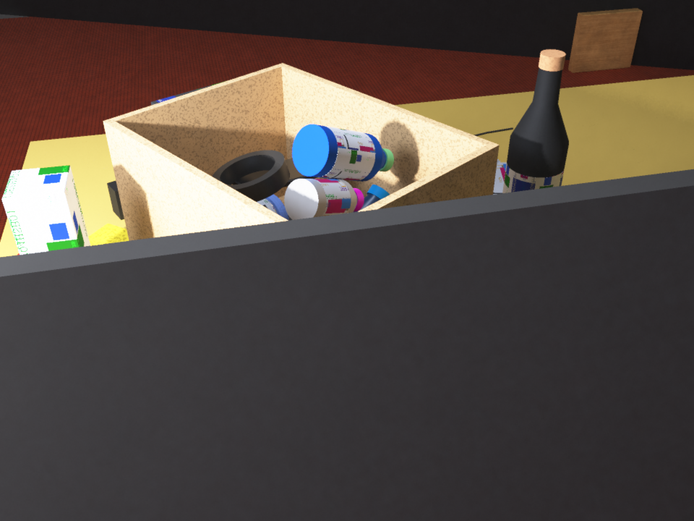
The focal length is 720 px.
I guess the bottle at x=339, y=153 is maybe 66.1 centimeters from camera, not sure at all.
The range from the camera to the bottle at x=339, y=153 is 83.4 centimeters.
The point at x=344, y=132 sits 85.4 centimeters from the camera.
